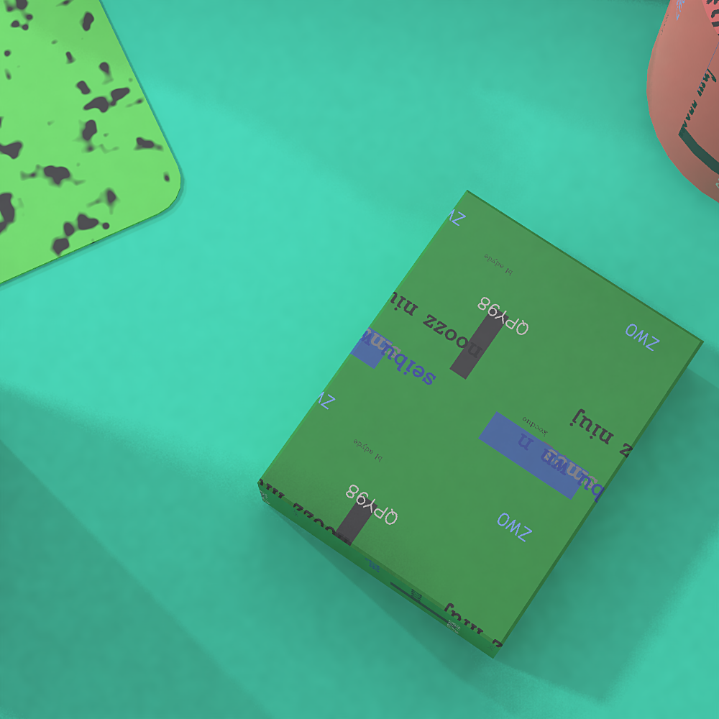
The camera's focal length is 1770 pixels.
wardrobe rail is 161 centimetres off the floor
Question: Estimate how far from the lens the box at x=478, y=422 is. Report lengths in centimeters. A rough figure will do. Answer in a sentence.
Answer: The box at x=478, y=422 has a depth from the camera of 44 centimetres.

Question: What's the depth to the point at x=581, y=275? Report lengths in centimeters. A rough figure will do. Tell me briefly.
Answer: The point at x=581, y=275 sits 45 centimetres from the camera.

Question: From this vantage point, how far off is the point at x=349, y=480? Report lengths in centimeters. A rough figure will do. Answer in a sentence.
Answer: Relative to the camera, the point at x=349, y=480 sits at a depth of 43 centimetres.

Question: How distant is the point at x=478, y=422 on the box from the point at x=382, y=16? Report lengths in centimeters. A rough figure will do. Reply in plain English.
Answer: Straight-line distance, the point at x=478, y=422 on the box to the point at x=382, y=16: 13 centimetres.

